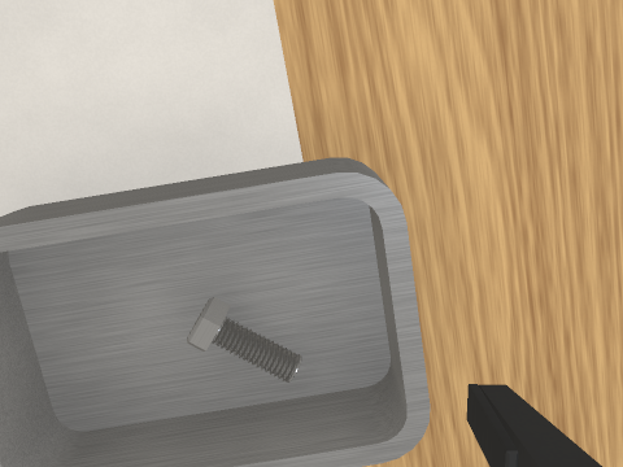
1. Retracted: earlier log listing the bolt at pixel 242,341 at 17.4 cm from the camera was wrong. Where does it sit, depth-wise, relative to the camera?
Approx. 18.2 cm.
